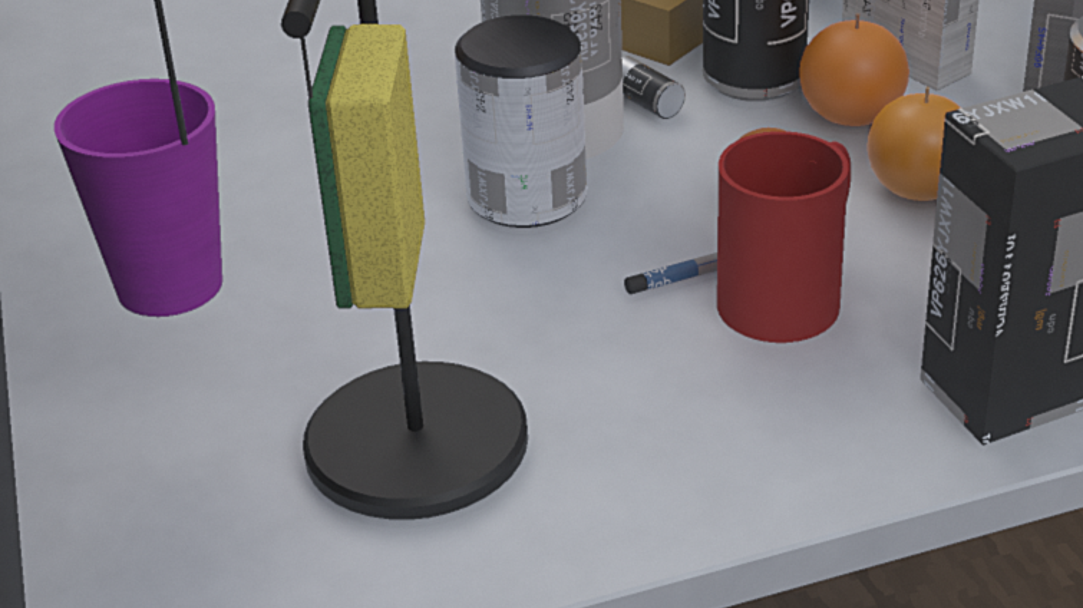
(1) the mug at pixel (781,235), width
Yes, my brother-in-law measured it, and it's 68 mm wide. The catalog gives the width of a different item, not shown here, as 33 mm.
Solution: 68 mm
